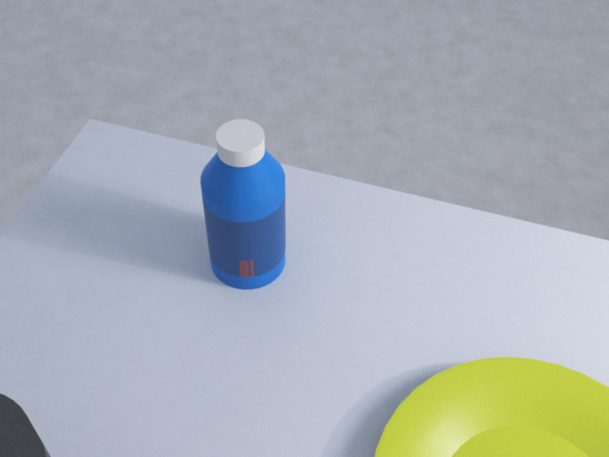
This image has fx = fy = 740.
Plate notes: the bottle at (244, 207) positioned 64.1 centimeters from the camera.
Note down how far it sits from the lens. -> 64.1 centimeters
